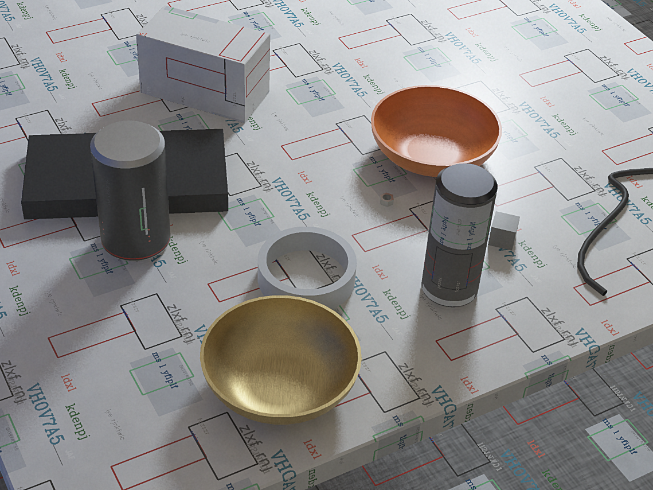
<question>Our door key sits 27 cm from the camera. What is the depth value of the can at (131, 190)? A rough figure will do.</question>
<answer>Its depth is about 105 cm.</answer>
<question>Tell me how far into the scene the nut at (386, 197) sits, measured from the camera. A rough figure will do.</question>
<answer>120 cm or so.</answer>
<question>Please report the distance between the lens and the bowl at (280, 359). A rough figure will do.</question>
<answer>Around 103 cm.</answer>
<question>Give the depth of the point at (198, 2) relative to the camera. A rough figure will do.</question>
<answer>About 145 cm.</answer>
